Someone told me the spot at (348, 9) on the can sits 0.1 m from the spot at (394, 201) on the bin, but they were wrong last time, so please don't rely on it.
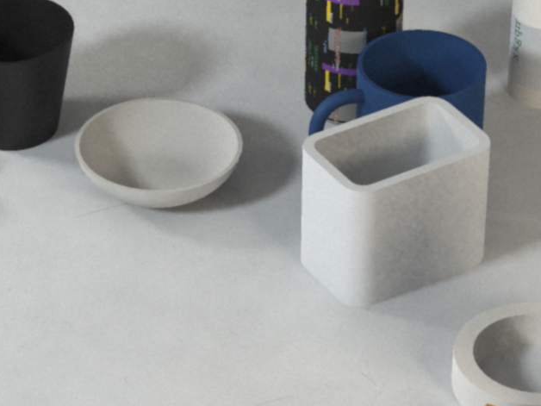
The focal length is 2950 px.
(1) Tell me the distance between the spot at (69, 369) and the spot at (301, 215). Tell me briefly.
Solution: 0.19 m
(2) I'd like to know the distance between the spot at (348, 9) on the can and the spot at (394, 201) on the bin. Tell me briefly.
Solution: Somewhere around 0.19 m.
